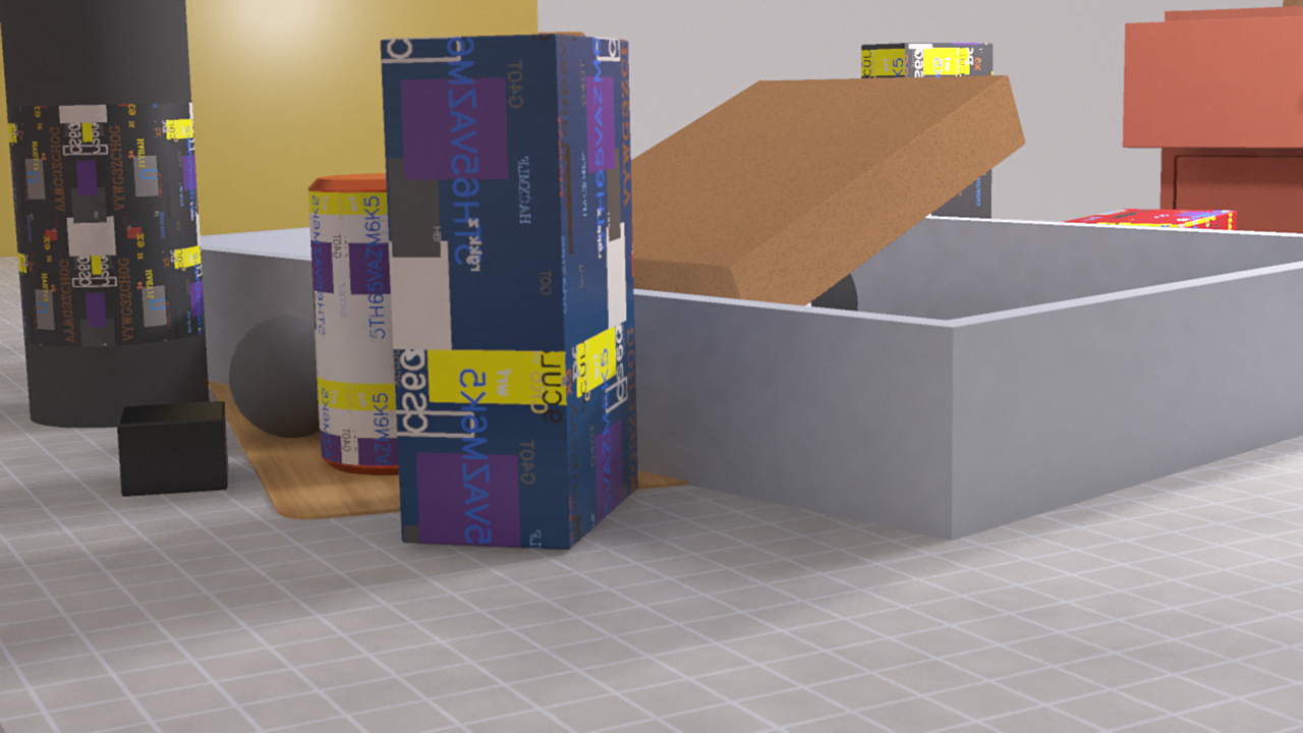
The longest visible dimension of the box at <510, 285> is 17.4 centimeters.
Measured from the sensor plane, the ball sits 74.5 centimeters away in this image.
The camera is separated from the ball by 74.5 centimeters.
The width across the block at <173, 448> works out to 3.9 centimeters.
